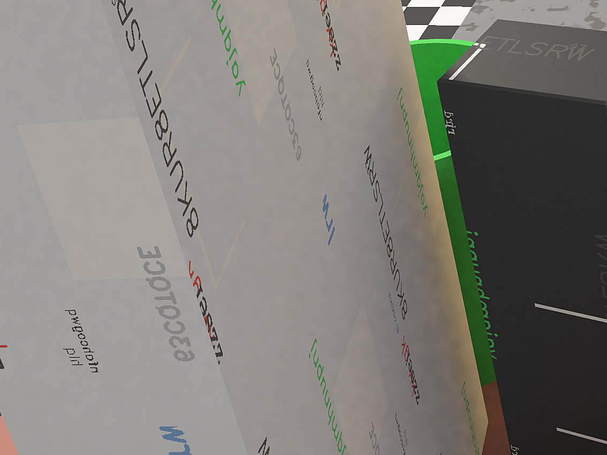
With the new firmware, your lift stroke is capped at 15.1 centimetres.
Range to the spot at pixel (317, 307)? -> It's about 40.6 centimetres away.
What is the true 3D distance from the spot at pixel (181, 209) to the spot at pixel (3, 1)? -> About 5.6 centimetres.
